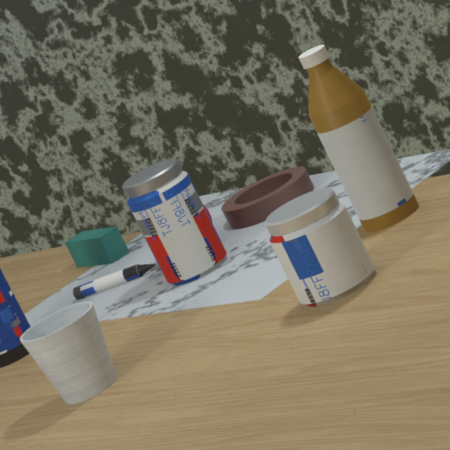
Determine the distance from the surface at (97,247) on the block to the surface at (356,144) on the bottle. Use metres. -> 0.57 m
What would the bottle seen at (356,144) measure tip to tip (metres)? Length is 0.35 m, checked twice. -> 0.35 m
